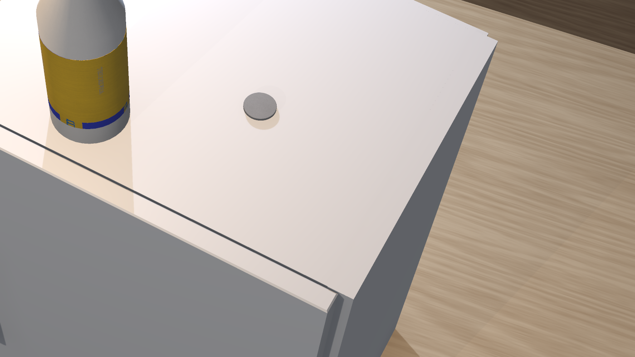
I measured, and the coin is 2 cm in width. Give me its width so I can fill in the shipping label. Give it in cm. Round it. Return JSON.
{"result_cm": 2}
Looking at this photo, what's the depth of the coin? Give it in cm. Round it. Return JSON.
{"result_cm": 70}
